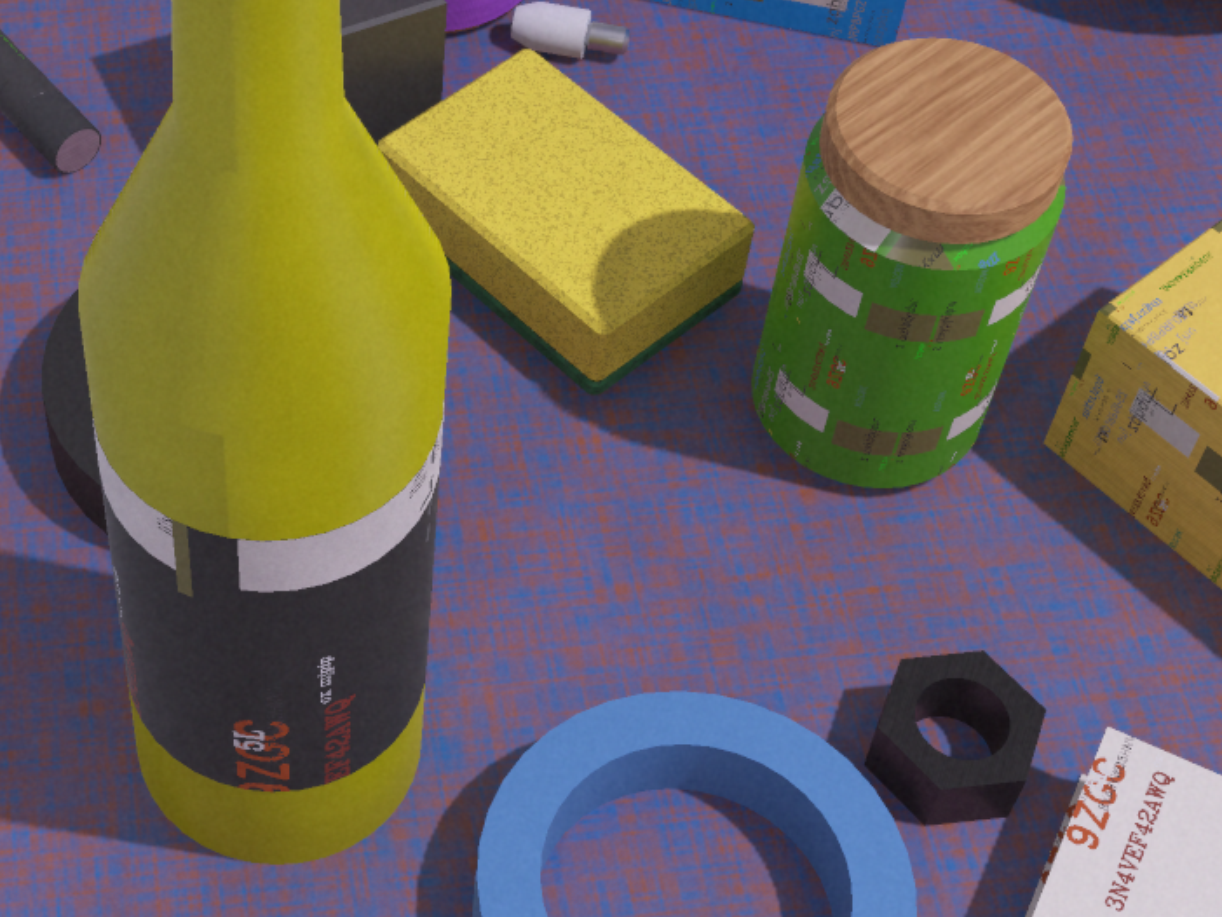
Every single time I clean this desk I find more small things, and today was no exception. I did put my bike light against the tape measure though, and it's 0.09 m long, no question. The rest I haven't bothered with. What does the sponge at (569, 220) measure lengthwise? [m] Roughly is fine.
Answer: Looks like 0.1 m.
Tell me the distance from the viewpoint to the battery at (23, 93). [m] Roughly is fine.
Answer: Close to 0.75 m.
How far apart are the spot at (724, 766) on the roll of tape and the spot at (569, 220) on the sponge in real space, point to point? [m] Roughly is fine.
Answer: Close to 0.18 m.
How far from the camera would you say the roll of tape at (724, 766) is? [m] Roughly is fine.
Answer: It's roughly 0.61 m from the lens.
